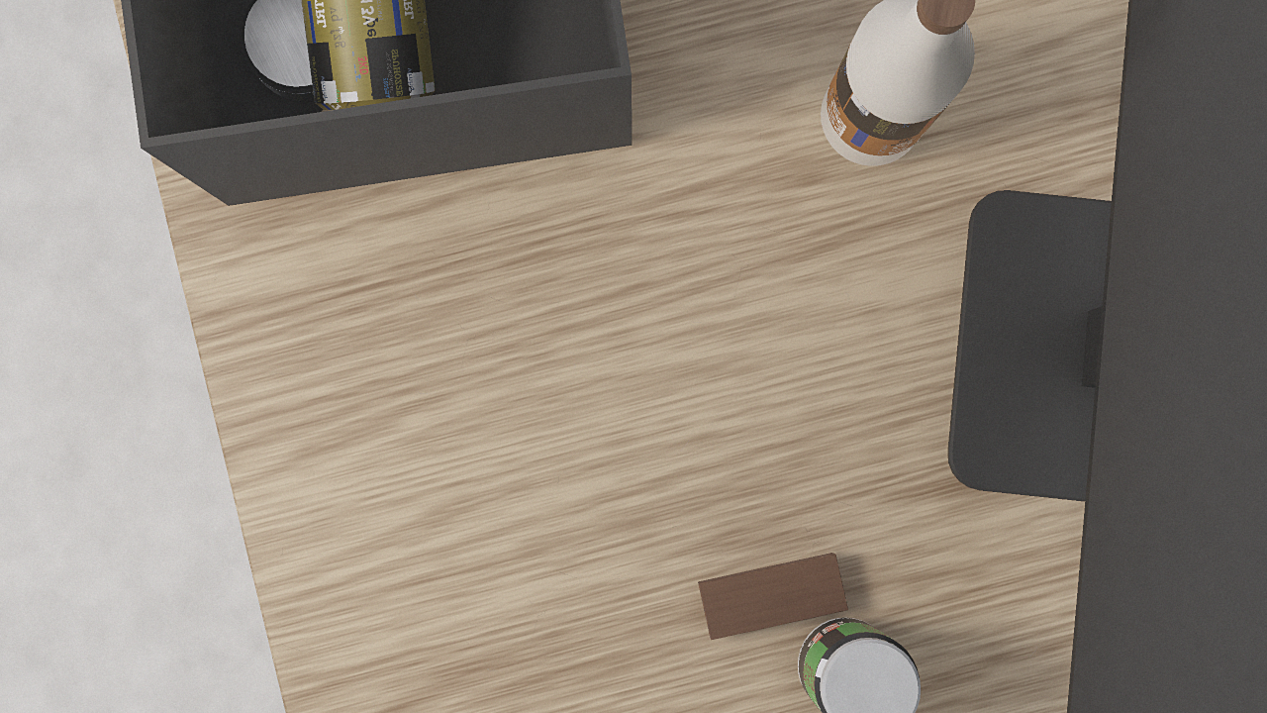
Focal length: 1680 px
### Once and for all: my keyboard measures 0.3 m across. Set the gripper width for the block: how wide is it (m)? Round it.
0.04 m

